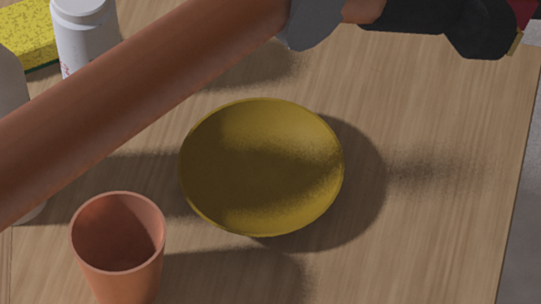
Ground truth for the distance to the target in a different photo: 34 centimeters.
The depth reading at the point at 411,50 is 176 centimeters.
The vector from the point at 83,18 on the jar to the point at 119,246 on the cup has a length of 21 centimeters.
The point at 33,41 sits 173 centimeters from the camera.
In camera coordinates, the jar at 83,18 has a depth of 162 centimeters.
